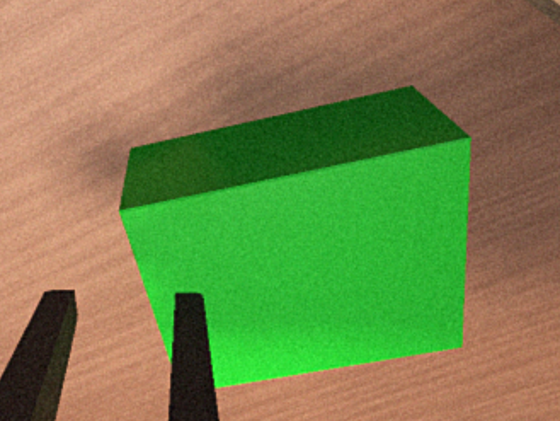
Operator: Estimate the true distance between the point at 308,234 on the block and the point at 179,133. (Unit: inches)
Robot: approx. 1.7 inches
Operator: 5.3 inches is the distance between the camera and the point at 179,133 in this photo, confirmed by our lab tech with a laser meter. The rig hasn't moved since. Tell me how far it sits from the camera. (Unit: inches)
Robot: 5.3 inches
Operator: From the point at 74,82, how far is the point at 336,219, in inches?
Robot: approx. 2.6 inches
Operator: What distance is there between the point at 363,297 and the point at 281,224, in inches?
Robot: approx. 1.1 inches
